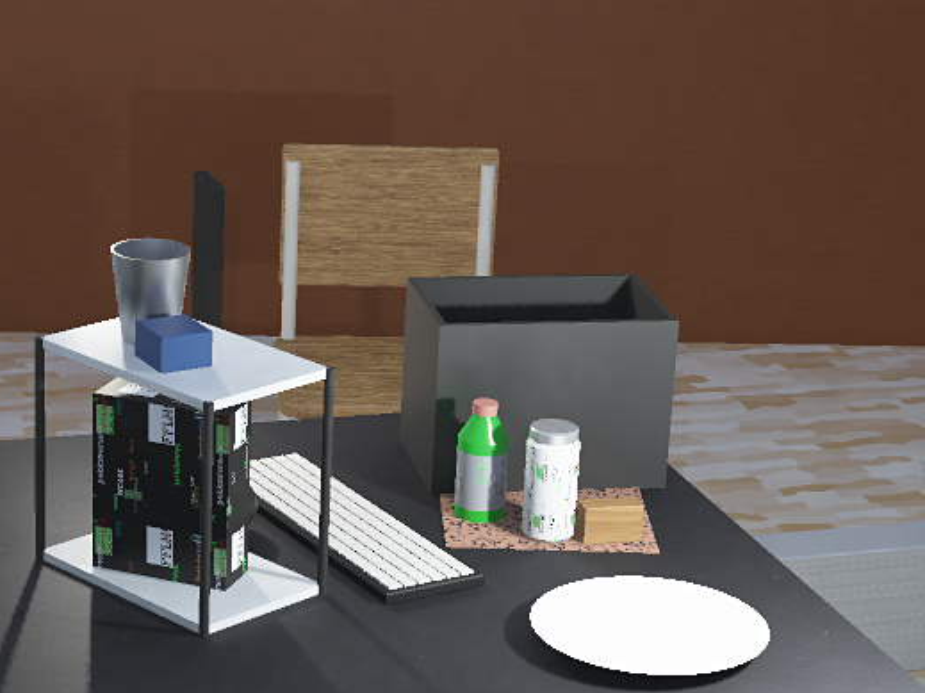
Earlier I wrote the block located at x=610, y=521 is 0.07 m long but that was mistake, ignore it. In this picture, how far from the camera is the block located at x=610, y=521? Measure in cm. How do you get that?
Actual span ~ 7.8 cm
Edges: (577, 522), (641, 518)
Span in pixels = sqrt((641 - 577)**2 + (522 - 518)**2) = 64 px
Focal length ~ 2680 px
Distance from the camera = focal length * actual span / span in pixels = 2680 * 7.8 / 64 = 326.6 cm
